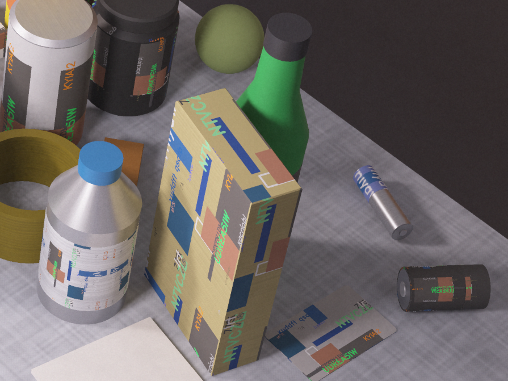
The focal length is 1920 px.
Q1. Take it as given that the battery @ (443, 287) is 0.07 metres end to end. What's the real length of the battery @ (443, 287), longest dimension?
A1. 0.07 metres

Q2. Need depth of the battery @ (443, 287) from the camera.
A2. 1.45 metres

